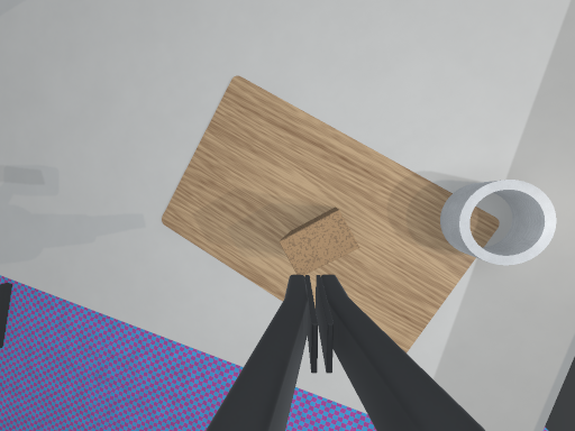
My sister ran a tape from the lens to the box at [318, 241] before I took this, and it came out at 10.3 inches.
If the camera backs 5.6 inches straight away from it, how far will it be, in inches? 15.9 inches
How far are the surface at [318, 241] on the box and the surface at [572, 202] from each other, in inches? 12.9 inches
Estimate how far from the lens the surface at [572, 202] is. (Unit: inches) 11.9 inches
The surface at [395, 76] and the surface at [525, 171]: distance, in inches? 8 inches
